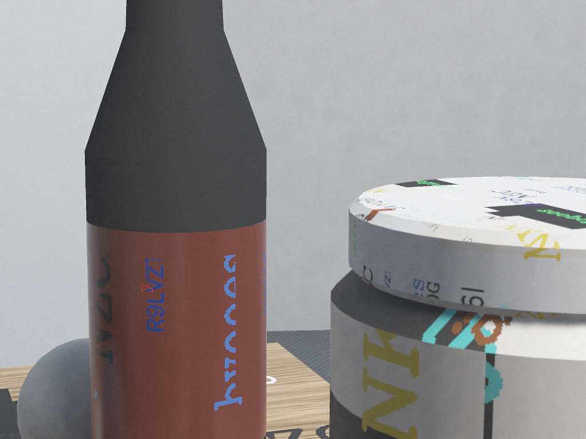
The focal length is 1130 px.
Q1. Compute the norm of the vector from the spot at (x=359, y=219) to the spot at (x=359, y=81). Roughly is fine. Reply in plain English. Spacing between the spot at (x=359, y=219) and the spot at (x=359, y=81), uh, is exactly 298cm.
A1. It comes to 298cm.

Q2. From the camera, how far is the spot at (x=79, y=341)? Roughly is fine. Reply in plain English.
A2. The camera is 47cm from the spot at (x=79, y=341).

